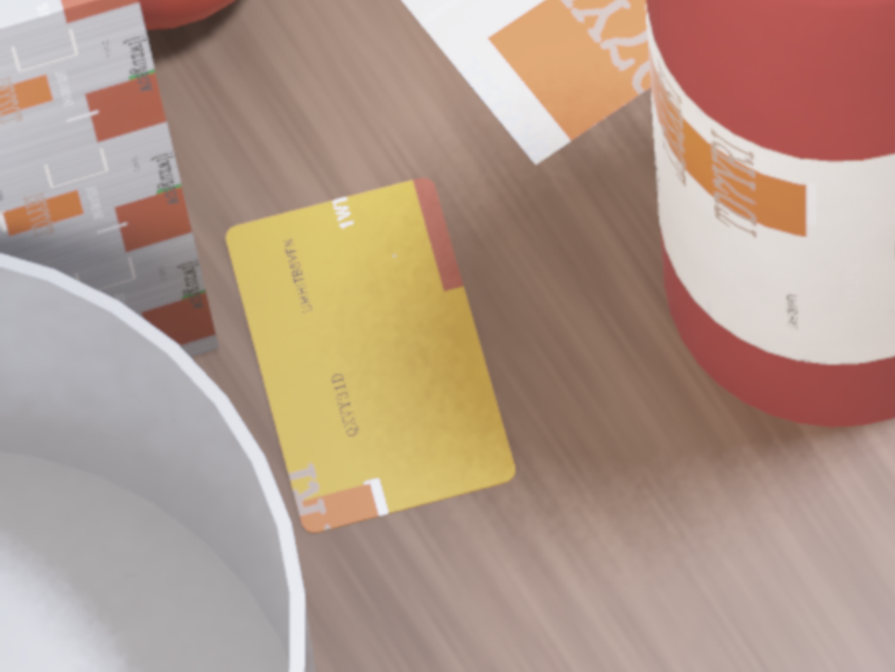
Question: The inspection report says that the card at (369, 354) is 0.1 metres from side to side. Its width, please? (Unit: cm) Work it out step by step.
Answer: True size ≈ 10.0 cm (from the question)
No estimate is needed, so the answer is 10.0 cm.
